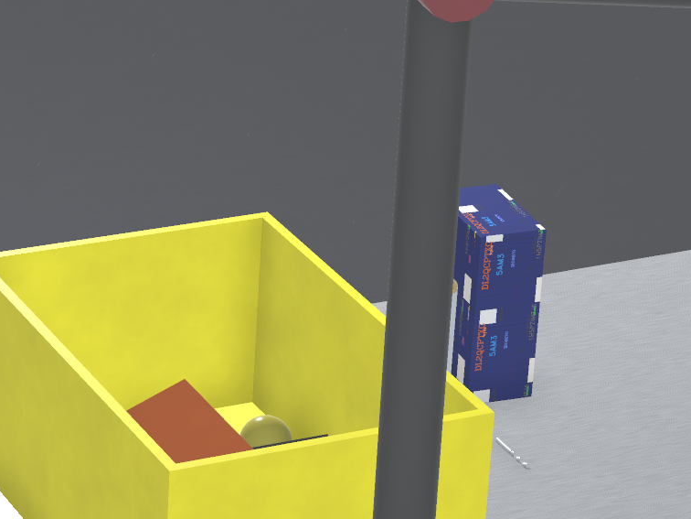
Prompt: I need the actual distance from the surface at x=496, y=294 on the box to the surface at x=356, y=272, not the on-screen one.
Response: Around 7 feet, point to point.

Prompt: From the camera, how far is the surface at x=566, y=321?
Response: The camera is 10.5 feet from the surface at x=566, y=321.

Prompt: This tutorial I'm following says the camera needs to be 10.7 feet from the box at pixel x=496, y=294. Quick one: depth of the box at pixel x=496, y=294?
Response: About 9.9 feet from the camera.

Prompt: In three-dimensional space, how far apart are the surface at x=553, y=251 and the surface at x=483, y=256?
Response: Roughly 7.4 feet in a straight line.

